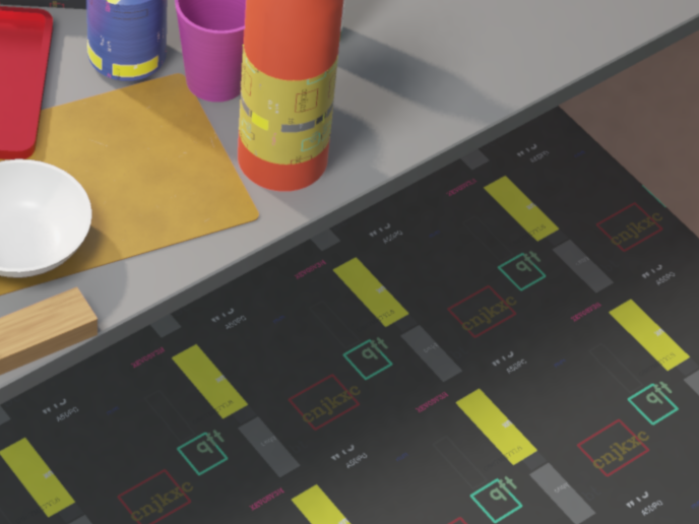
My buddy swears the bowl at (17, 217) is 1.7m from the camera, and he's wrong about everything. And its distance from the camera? 2.15m
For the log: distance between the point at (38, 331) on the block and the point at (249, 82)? 0.3m
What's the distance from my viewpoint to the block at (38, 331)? 2.05m
